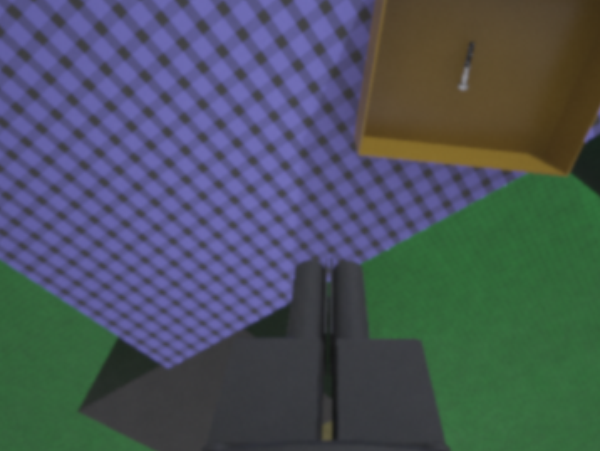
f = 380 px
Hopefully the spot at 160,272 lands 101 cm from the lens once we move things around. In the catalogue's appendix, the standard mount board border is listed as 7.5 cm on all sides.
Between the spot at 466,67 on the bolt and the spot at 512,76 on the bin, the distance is 5.3 cm.
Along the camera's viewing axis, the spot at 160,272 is 53.2 cm out.
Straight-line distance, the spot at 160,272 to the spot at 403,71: 39.3 cm.
